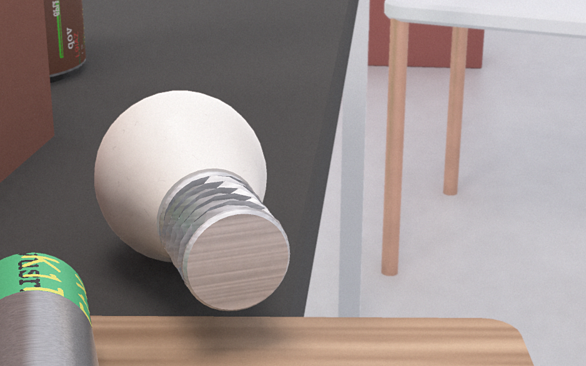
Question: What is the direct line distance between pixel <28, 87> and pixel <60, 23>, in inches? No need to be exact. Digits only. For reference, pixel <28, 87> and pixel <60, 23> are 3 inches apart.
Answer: 3

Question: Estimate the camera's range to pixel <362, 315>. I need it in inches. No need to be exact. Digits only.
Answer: 56

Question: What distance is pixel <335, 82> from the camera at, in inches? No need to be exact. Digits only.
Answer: 16

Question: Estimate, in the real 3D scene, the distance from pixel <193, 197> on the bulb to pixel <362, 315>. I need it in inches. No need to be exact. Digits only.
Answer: 48

